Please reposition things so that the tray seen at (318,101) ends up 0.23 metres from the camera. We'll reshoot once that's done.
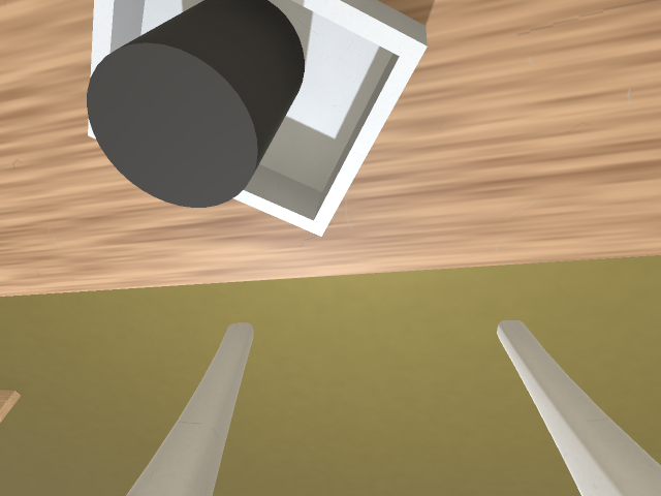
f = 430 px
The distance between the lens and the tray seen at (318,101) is 0.18 metres.
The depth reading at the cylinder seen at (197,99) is 0.11 metres.
